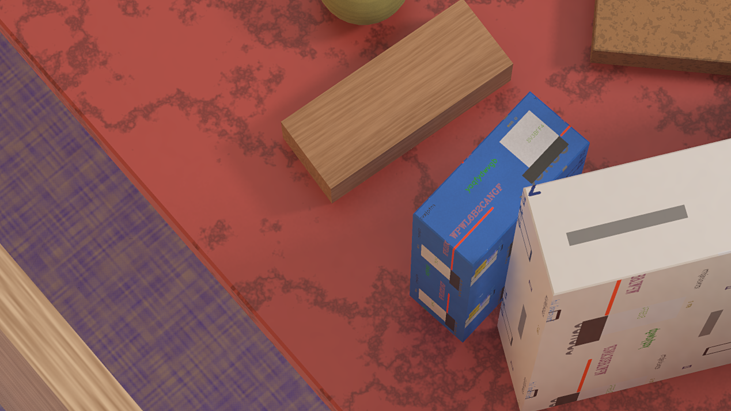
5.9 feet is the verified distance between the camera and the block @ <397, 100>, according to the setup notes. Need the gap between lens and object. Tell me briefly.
According to the information above, 5.9 feet.

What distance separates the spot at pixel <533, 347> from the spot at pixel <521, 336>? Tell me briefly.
0.2 feet

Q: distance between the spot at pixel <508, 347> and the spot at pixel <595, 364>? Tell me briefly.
0.3 feet

